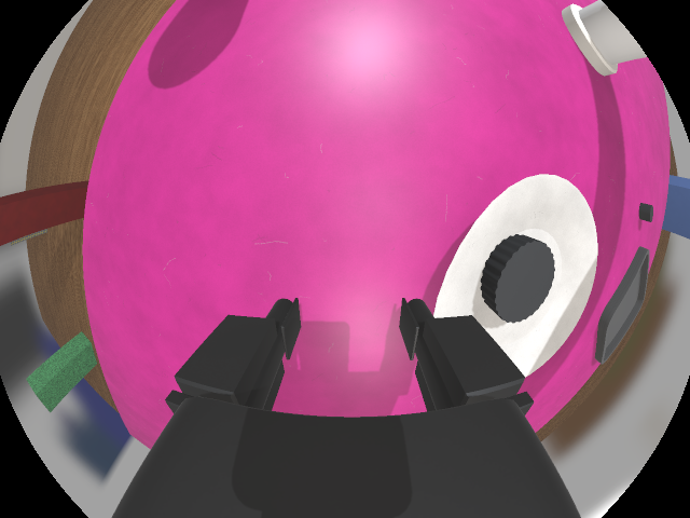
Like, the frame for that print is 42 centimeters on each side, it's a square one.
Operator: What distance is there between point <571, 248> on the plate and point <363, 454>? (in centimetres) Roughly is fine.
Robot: That's roughly 20 centimeters.
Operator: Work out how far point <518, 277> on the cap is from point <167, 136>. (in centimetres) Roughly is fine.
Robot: The distance is about 24 centimeters.
